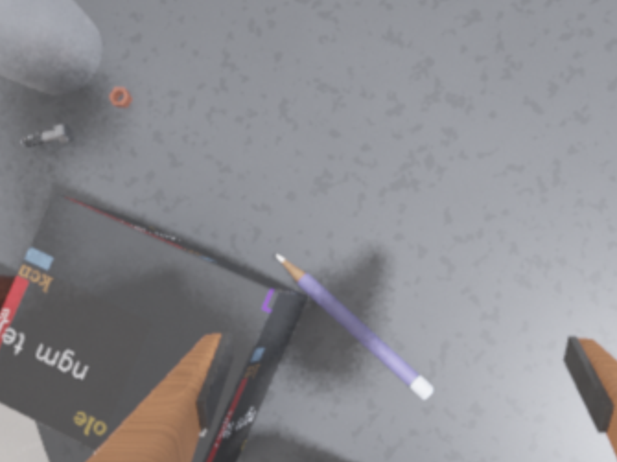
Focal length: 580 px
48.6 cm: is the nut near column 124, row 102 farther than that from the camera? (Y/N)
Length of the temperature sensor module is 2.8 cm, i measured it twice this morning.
N

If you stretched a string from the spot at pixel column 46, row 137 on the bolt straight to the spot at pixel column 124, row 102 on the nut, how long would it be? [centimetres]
4.7

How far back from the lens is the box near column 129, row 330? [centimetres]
25.6

